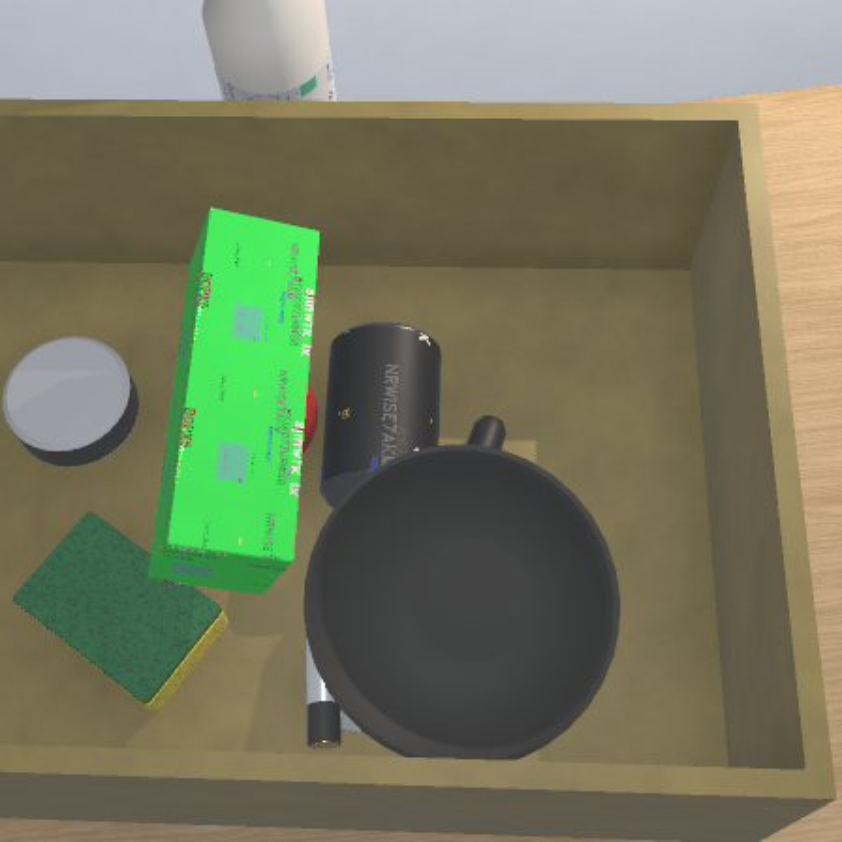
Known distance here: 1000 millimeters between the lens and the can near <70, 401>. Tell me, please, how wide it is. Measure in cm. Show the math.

Depth = 100.0 cm, as given
Edges: (14, 430), (128, 373)
Span in pixels = √((128 - 14)² + (430 - 373)²) = 127 px
Focal length ≈ 1240 px
Physical span = depth · span in pixels / focal length = 100.0 · 127 / 1240 = 10.2 cm
